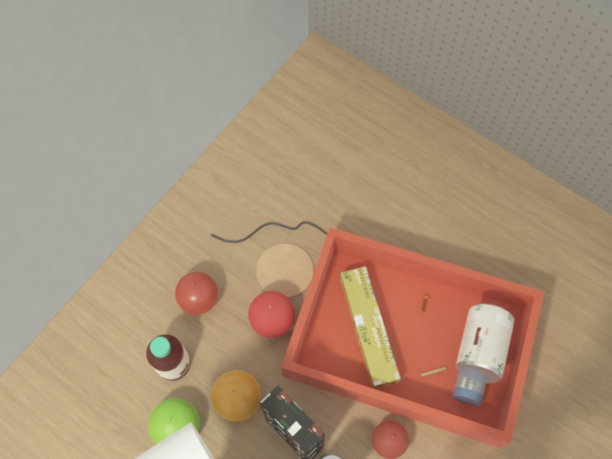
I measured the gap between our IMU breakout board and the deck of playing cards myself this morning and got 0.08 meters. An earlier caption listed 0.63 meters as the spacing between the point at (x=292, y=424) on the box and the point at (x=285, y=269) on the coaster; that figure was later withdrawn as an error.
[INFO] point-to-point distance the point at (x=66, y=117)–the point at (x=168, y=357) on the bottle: 1.58 meters
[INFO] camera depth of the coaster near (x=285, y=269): 1.37 meters
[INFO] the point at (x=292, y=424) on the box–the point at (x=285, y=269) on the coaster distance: 0.35 meters
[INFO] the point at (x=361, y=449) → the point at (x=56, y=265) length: 1.42 meters
